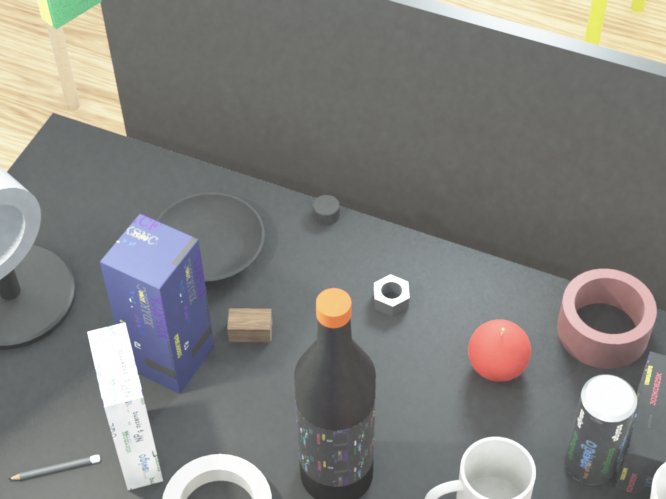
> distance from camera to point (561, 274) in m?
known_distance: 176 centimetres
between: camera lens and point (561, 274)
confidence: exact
1.76
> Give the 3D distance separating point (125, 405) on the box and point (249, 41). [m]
0.61
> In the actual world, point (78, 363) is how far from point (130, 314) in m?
0.14
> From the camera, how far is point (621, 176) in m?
1.58
